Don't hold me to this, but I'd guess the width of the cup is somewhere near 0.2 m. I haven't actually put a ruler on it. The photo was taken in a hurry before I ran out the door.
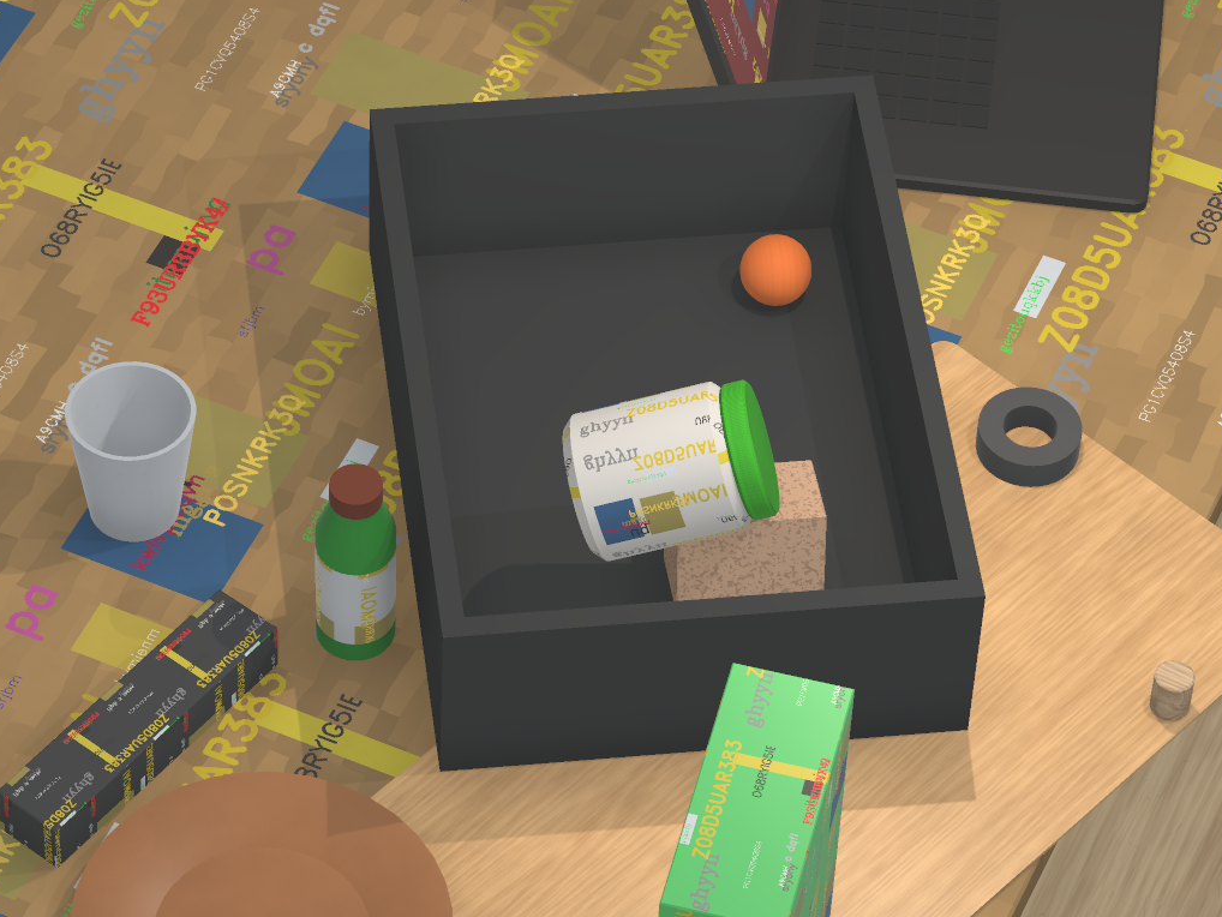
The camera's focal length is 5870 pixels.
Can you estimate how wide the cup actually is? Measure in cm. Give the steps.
Distance from the camera ≈ 333.8 cm
Opposite edges: (75, 451), (189, 451)
Apparent size = 189 - 75 = 114 px
Physical size = distance from the camera × apparent size / focal length = 333.8 × 114 / 5870 = 6.5 cm
